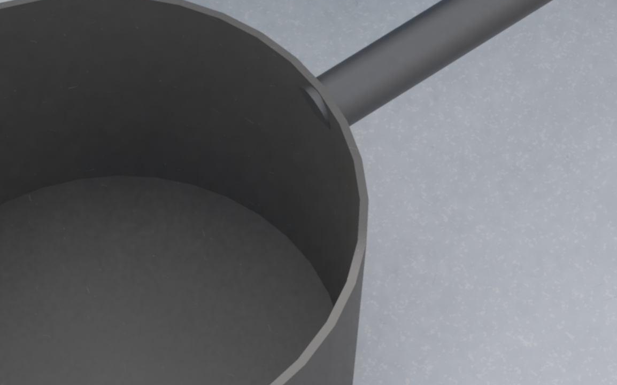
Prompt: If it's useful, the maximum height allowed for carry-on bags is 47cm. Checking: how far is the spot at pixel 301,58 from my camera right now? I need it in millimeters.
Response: 757

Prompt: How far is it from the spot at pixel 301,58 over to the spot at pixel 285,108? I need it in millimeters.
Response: 131

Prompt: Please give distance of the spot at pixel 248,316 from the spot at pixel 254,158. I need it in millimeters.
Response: 64

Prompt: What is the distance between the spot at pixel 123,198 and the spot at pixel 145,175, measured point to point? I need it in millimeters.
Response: 14

